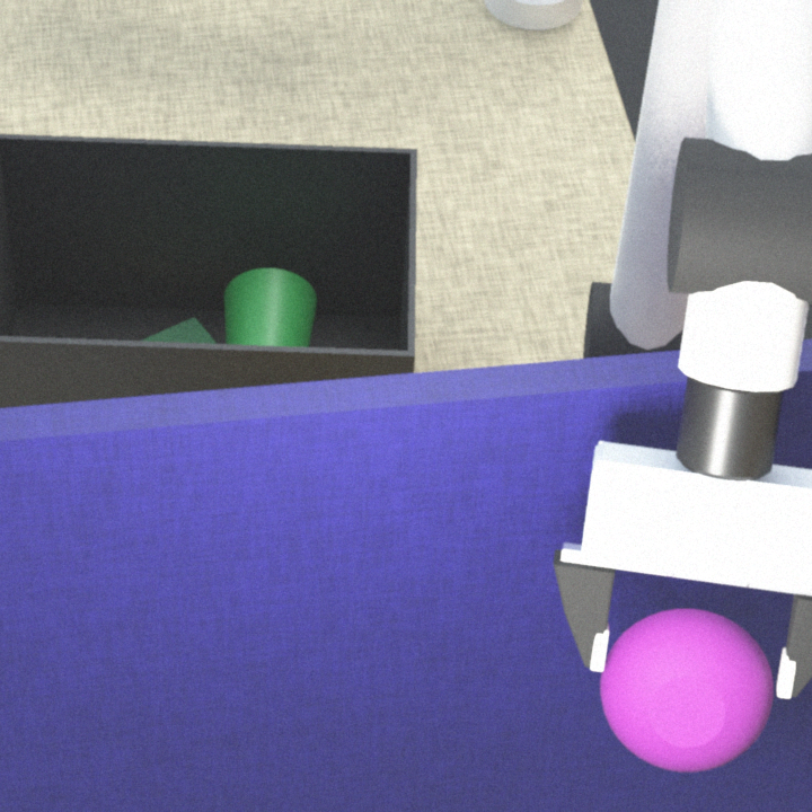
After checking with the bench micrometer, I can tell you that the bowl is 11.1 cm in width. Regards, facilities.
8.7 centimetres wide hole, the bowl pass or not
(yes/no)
no
